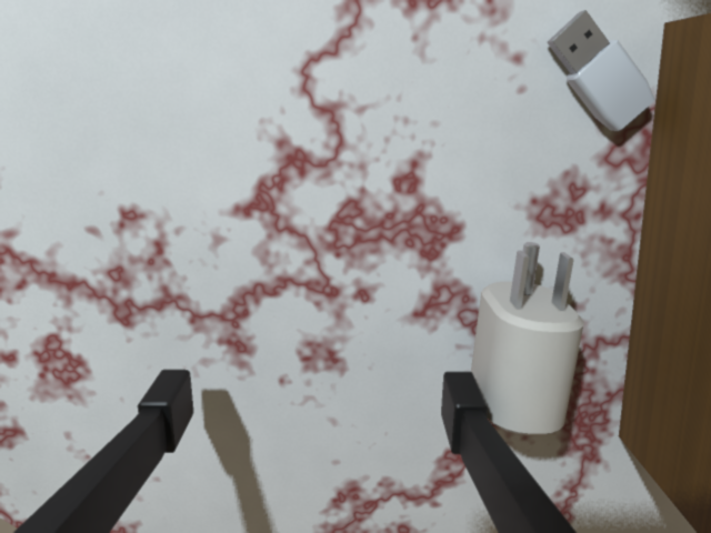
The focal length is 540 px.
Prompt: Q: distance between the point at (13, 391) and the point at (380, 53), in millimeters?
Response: 168 mm.

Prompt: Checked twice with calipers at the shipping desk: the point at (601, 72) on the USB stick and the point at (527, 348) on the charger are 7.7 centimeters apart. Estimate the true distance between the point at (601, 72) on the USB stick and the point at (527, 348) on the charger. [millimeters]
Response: 77 mm.

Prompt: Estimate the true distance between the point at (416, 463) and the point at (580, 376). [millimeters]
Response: 64 mm.

